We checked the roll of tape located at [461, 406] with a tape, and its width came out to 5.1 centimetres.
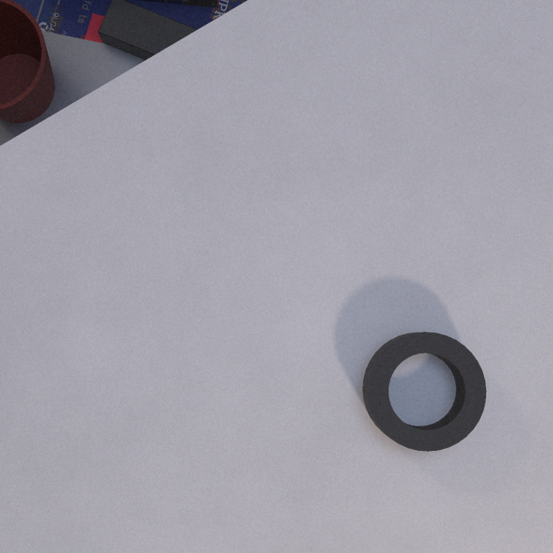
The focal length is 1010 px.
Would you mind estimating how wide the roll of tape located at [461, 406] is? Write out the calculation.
True size = 5.1 cm (from the question)
No estimate is needed, so the answer is 5.1 cm.
